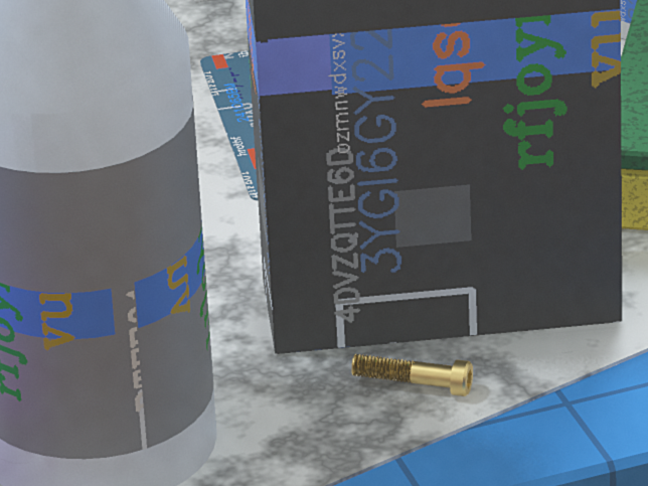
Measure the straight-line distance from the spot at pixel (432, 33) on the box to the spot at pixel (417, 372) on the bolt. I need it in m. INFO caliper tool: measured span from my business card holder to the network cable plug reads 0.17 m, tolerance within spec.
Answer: 0.09 m
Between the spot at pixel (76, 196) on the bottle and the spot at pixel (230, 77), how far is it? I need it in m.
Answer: 0.235 m
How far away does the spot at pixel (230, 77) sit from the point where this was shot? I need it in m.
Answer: 1.147 m
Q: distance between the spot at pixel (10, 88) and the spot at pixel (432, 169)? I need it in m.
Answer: 0.135 m
